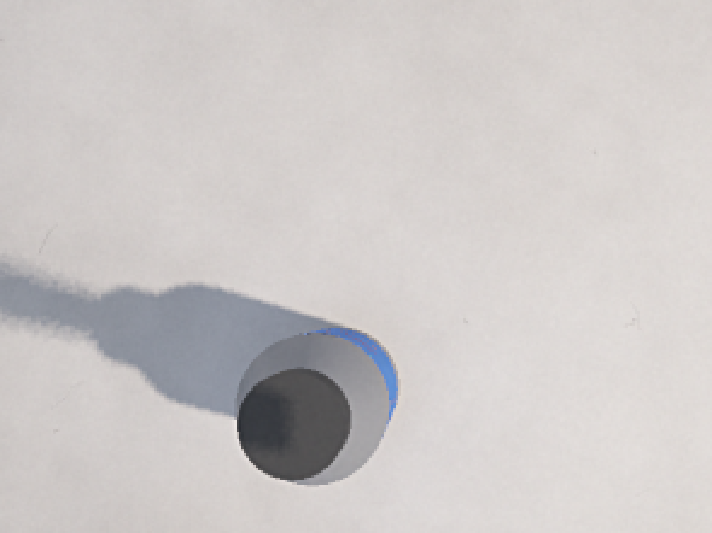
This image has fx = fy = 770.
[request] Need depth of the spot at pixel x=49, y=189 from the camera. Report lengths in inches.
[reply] About 13.1 inches.
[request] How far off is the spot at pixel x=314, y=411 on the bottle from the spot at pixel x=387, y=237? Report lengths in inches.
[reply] About 4.7 inches.
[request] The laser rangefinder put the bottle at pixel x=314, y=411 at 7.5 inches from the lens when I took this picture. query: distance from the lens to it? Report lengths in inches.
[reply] 7.5 inches.
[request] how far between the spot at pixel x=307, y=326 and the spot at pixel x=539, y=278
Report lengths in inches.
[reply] About 3.5 inches.
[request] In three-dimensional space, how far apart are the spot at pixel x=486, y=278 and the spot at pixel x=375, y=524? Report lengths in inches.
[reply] About 4 inches.
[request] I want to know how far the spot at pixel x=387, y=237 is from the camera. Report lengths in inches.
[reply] About 11.3 inches.
